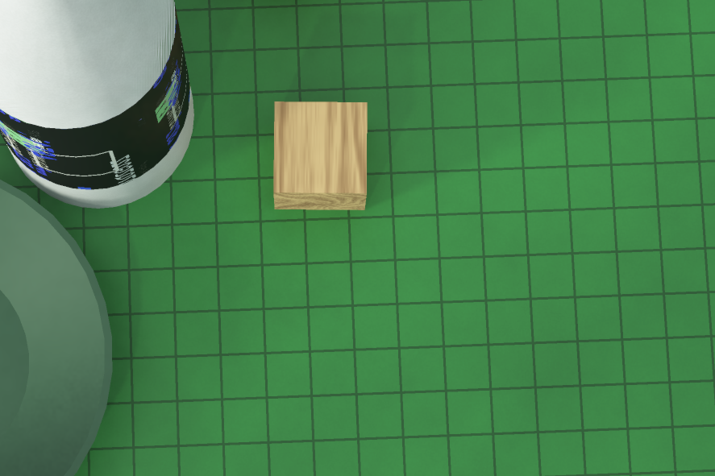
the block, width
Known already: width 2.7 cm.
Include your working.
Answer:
True span ≈ 2.7 cm (as stated)
No estimate is needed, so the answer is 2.7 cm.
